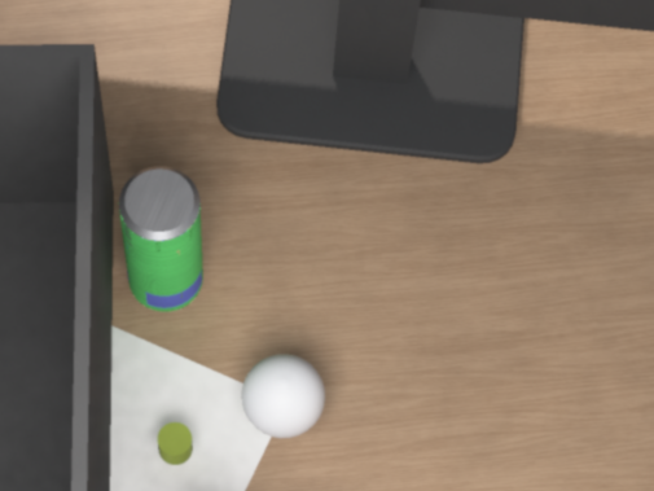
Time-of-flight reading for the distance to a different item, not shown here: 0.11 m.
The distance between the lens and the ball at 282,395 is 1.37 m.
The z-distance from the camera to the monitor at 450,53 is 1.53 m.
